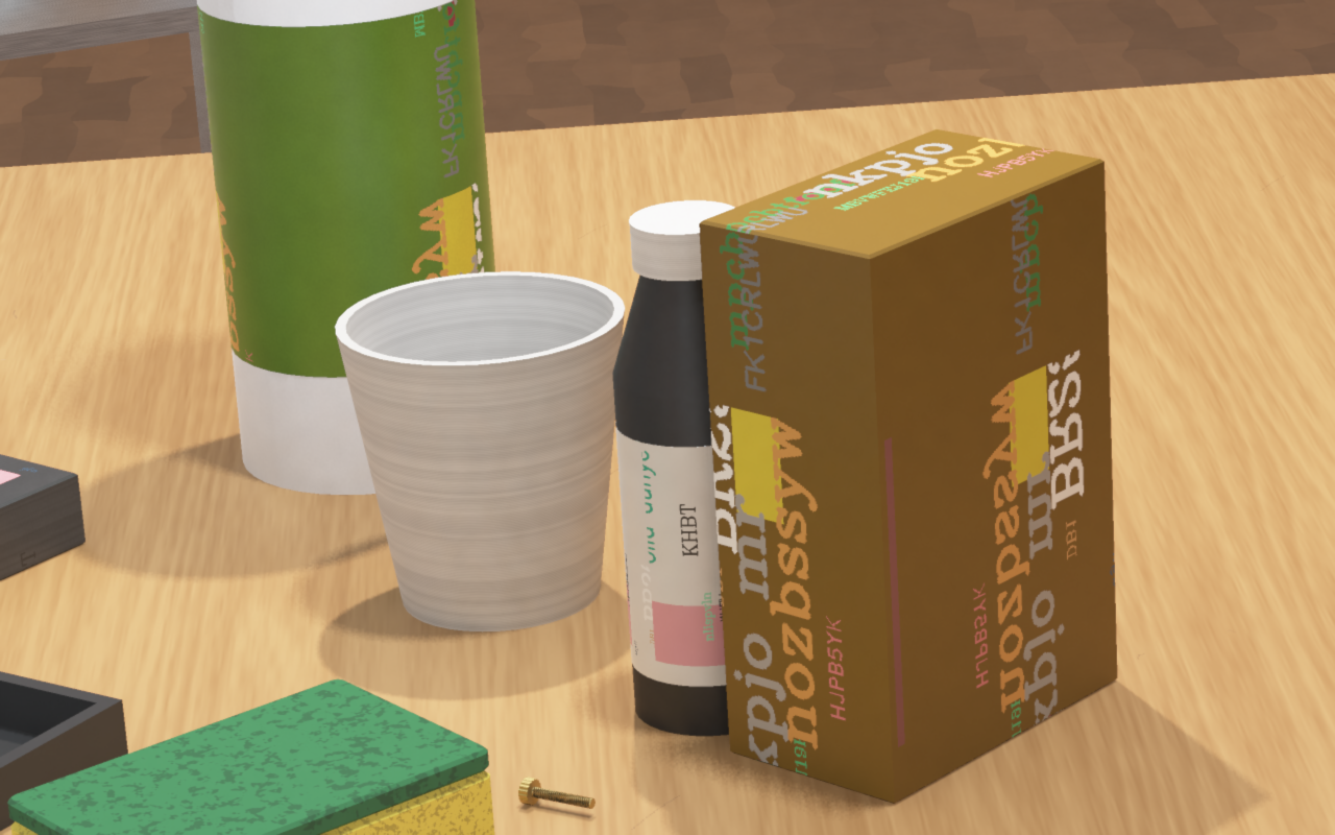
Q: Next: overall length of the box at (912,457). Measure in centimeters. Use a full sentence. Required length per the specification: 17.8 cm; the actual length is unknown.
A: The span of the box at (912,457) along its longest direction is 17.2 cm.
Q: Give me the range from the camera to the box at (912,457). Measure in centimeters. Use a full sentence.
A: The box at (912,457) has a depth from the camera of 109.1 cm.
